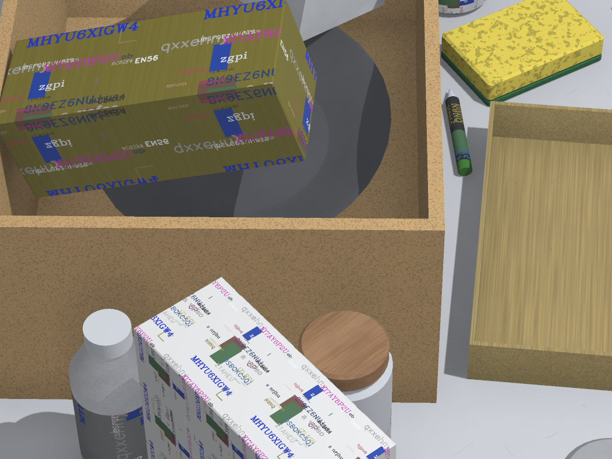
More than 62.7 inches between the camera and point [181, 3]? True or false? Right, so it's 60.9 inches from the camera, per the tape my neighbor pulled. false
